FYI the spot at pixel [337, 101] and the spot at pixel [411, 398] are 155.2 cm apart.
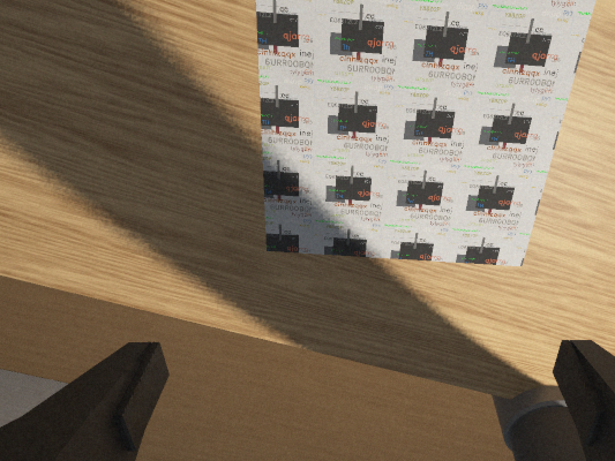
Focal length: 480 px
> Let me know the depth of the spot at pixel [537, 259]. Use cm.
The camera is 36.8 cm from the spot at pixel [537, 259].
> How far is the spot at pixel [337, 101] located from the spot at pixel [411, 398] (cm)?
I'll go with the given 155.2 cm.
